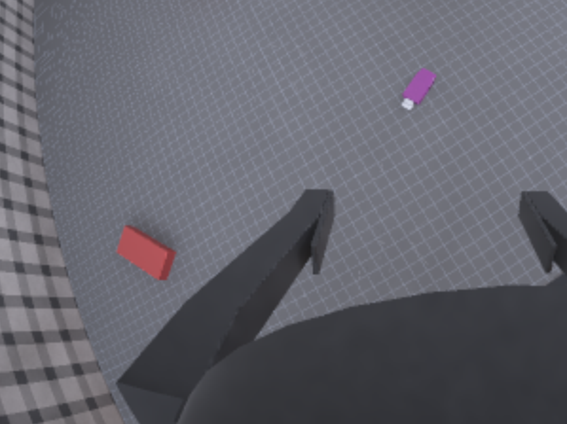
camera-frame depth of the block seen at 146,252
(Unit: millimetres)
370 millimeters
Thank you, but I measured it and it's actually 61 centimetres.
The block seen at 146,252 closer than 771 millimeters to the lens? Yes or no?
yes
